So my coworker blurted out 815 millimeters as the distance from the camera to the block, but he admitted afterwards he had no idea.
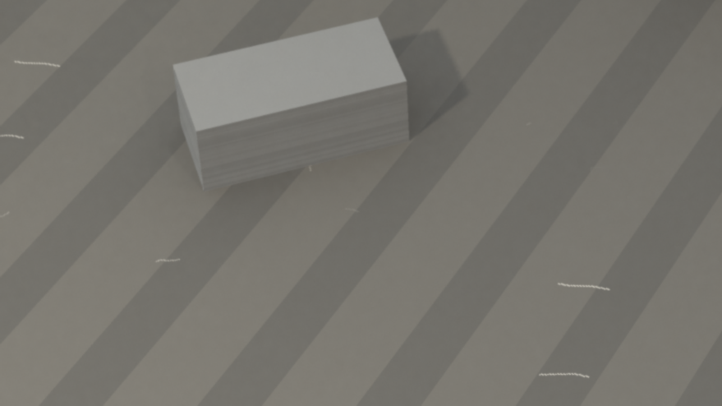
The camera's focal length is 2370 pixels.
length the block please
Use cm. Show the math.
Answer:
Depth ≈ 72.1 cm
Edge pixels: (182, 129), (404, 78)
Apparent size = √((404 - 182)² + (129 - 78)²) = 228 px
Real size = depth · apparent size / focal length = 72.1 · 228 / 2370 = 6.9 cm
